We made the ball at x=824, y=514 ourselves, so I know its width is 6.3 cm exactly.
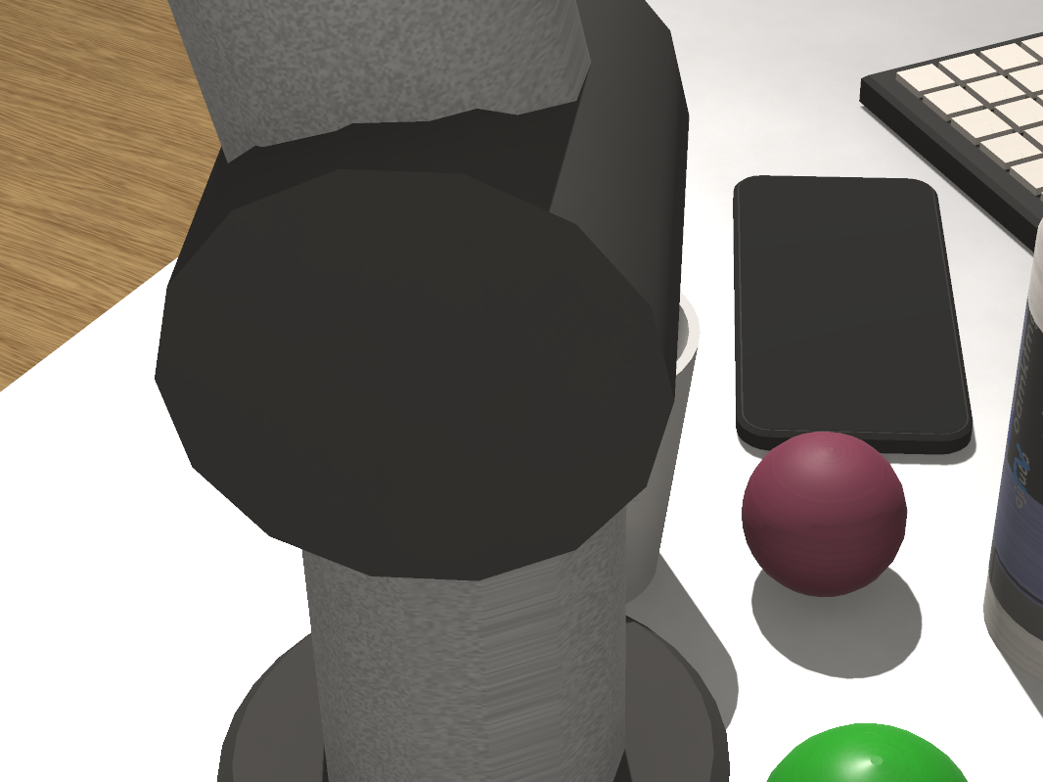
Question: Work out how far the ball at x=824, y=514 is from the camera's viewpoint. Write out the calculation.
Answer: Actual size = 6.3 cm (as stated)
Edge pixels: (742, 514), (906, 514)
Size in the image = 906 - 742 = 164 px
Focal length ≈ 2140 px
Depth = focal length * actual size / size in the image = 2140 * 6.3 / 164 = 82.2 cm
